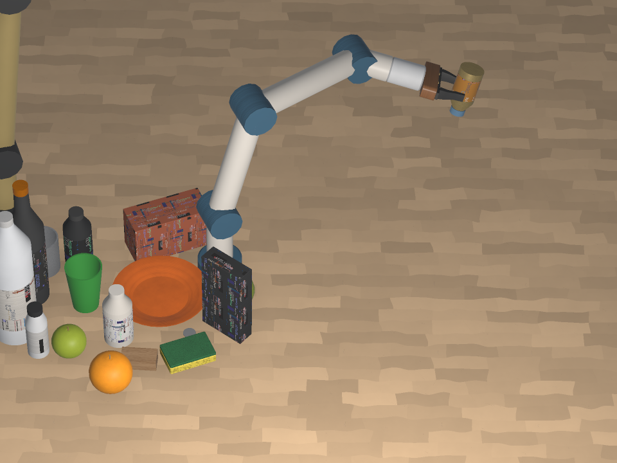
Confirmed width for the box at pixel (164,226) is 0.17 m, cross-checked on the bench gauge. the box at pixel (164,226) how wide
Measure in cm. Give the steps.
Actual span ≈ 17.0 cm, as given
No estimate is needed, so the answer is 17.0 cm.
